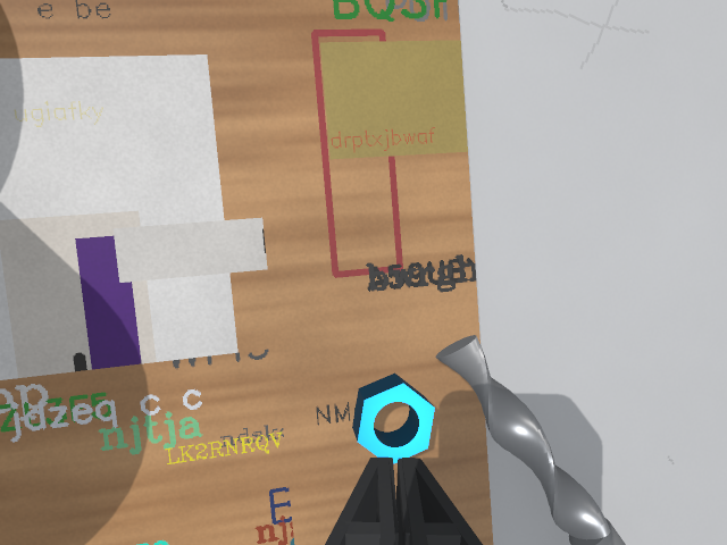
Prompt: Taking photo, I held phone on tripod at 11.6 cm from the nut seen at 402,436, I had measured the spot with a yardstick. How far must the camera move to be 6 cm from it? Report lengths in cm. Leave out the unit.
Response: 5.6

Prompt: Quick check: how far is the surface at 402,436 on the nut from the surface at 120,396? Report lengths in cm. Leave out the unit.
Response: 6.8

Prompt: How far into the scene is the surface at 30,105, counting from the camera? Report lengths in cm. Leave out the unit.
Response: 10.3

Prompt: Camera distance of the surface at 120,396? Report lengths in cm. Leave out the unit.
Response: 10.9

